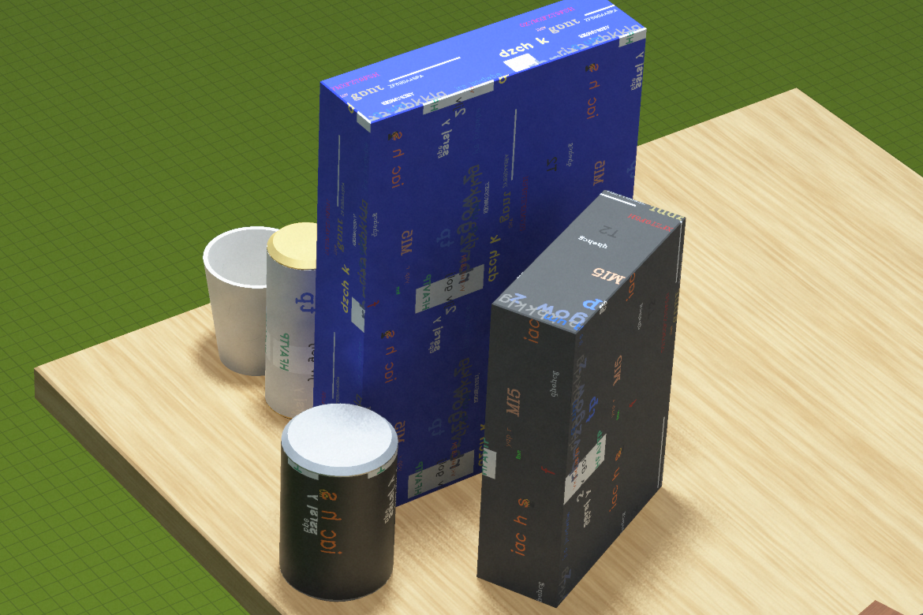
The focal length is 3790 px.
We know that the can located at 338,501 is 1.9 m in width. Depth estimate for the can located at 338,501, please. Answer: approximately 2.38 m
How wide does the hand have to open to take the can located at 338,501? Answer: It looks closer to 0.07 m, so I'd double-check that 1.9 m.
